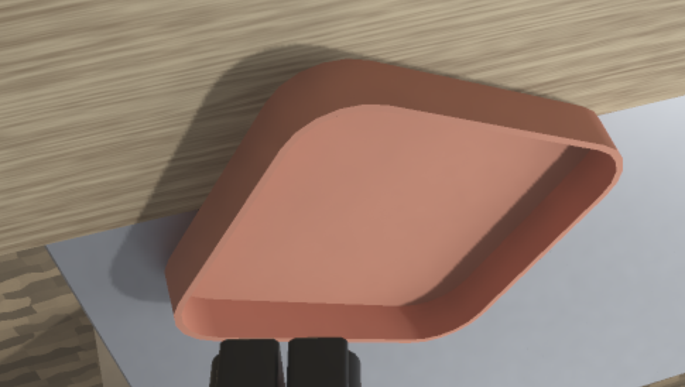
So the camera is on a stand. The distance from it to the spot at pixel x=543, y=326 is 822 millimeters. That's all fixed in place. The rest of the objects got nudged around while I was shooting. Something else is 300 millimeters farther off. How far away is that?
It works out to 1122 millimeters.
